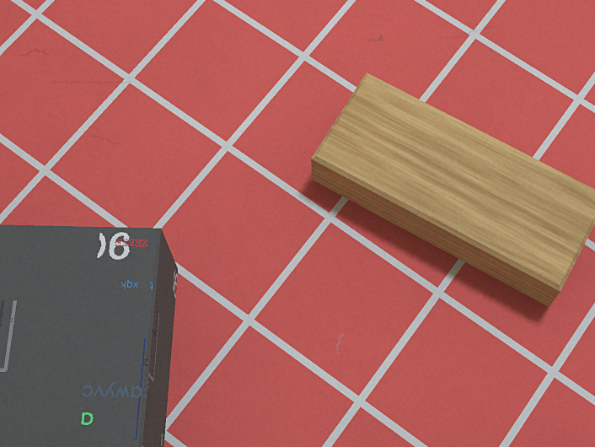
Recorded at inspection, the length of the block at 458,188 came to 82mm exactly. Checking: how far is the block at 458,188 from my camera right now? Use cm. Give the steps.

True size = 8.2 cm (as stated)
Edge pixels: (332, 124), (580, 252)
Size in the image = sqrt((580 - 332)^2 + (252 - 124)^2) = 279 px
Focal length: about 1050 px
Depth = focal length * true size / size in the image = 1050 * 8.2 / 279 = 30.9 cm
